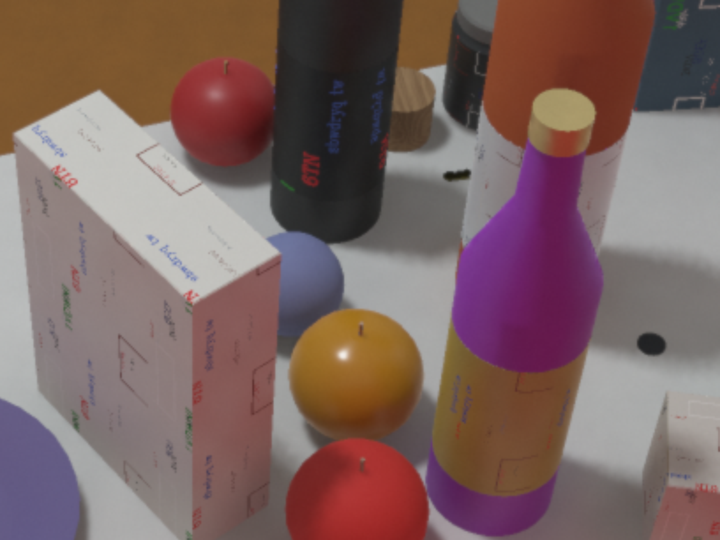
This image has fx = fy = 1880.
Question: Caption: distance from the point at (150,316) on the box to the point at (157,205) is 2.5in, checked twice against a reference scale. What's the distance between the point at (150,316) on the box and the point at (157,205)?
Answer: 2.5in

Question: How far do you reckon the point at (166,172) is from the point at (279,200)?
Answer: About 11.8in

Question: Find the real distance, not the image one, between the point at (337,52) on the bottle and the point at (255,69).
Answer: About 6.6in

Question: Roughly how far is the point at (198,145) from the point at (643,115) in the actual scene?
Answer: About 14.2in

